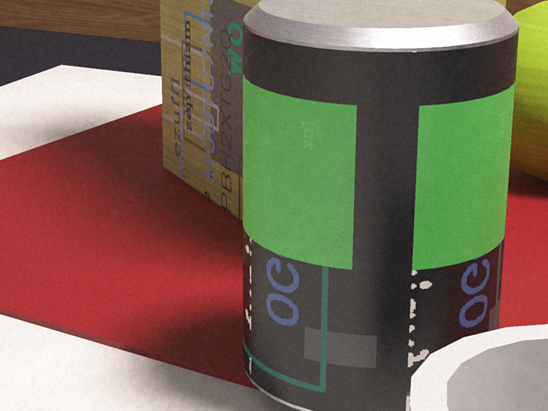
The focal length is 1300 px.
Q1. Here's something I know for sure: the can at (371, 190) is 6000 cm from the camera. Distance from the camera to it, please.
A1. 6000 cm can't be right. It looks like about 32.9 cm.

